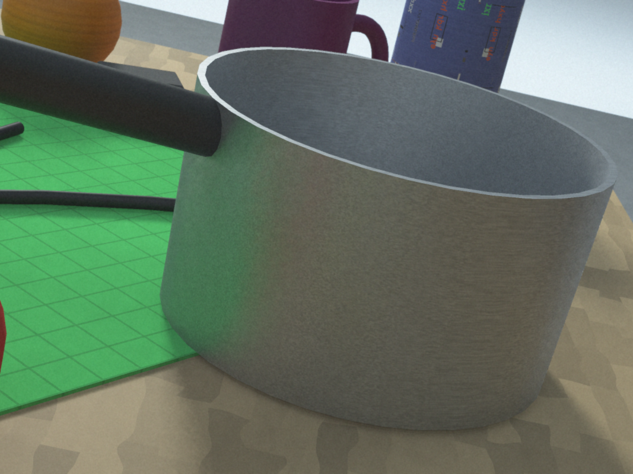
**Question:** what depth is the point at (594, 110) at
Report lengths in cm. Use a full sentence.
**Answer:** The point at (594, 110) is at a depth of 514.3 cm.

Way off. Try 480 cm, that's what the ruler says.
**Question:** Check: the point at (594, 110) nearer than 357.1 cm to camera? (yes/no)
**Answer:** No

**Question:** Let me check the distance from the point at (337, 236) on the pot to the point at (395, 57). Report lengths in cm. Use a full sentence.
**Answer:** The distance from the point at (337, 236) on the pot to the point at (395, 57) is 38.5 cm.

